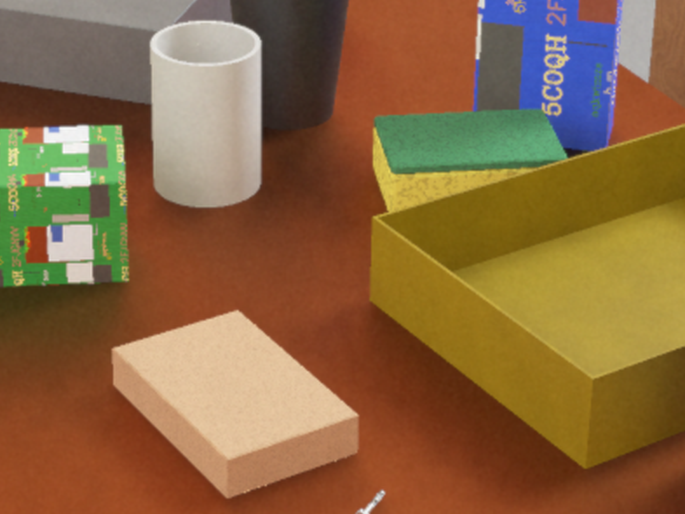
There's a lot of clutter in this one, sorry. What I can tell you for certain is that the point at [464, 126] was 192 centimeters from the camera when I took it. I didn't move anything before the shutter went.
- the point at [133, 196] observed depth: 190.3 centimeters
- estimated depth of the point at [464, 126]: 192 centimeters
